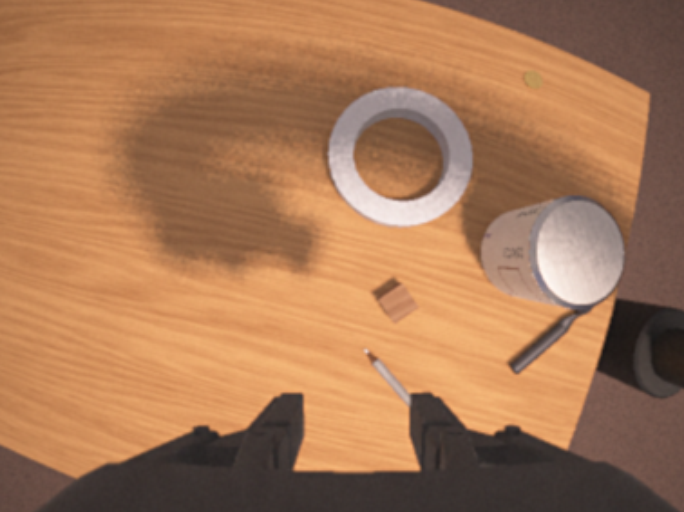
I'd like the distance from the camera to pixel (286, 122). 37.4 cm.
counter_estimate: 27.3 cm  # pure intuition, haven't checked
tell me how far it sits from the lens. 37.4 cm.
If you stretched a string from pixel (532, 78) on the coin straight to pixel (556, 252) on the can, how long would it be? 19.9 cm.
